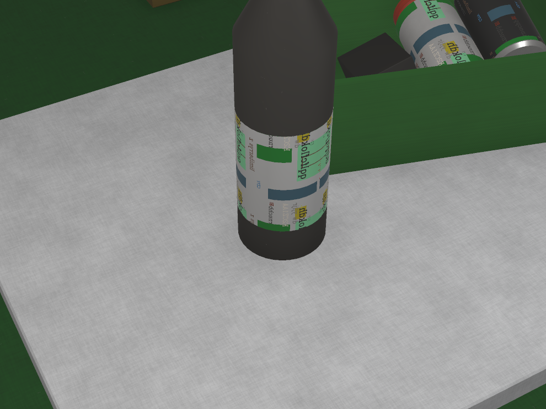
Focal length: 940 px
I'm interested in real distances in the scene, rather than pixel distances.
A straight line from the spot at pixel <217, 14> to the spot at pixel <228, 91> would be 1327 millimeters long.
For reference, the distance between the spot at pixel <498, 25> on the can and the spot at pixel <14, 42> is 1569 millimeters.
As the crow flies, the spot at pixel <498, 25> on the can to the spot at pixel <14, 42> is 1569 millimeters.
